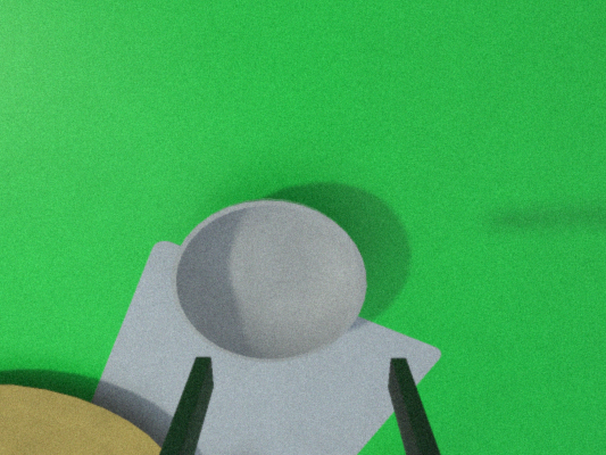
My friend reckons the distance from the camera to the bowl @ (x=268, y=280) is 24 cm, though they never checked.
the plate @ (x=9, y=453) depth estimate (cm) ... 35.5
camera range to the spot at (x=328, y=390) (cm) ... 34.2
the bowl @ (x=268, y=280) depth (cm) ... 28.7
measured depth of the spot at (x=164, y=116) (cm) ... 24
